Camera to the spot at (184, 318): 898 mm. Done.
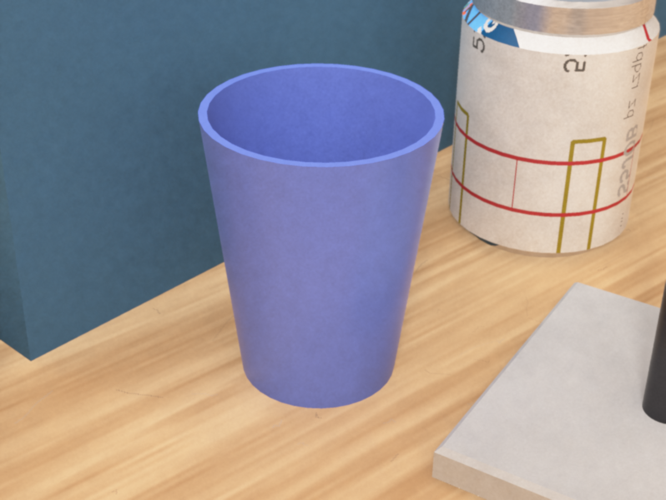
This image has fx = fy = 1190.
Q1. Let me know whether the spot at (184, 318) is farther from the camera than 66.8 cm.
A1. Yes

